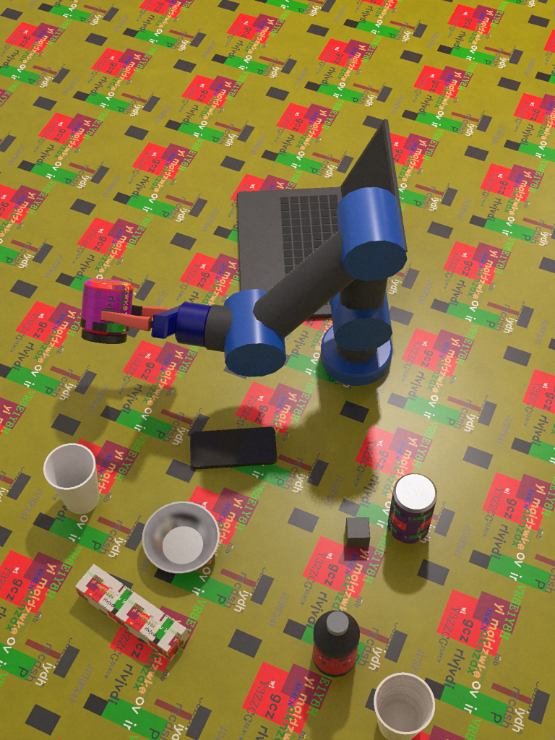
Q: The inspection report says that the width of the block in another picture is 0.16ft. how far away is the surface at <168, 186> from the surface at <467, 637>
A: approx. 3.4ft
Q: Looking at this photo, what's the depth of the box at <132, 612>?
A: approx. 5.1ft
